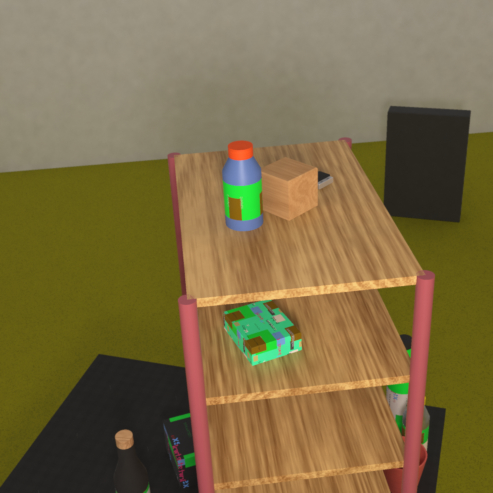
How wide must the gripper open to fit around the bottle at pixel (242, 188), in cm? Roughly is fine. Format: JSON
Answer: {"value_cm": 5}
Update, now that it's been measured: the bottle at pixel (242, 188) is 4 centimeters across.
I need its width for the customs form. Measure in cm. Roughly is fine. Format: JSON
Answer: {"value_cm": 4}
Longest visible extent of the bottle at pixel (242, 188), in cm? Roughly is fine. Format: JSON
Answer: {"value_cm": 9}
